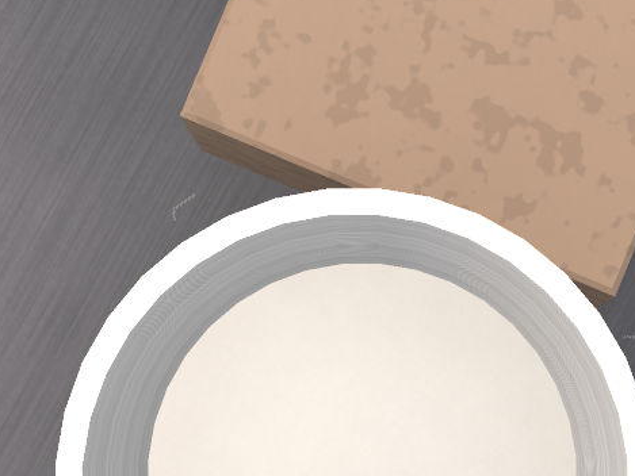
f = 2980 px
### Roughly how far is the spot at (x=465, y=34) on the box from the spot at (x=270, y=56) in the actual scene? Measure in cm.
2.6

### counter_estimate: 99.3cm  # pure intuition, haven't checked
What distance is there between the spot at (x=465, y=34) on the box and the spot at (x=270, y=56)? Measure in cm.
2.6

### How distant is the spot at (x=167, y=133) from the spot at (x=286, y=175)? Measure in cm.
2.9

